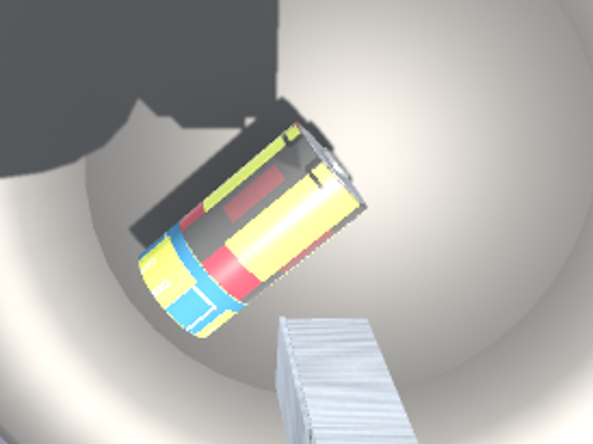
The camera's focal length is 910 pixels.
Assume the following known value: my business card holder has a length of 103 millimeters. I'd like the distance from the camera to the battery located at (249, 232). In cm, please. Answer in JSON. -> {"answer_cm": 20.5}
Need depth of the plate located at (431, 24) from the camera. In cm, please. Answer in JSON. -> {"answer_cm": 21.9}
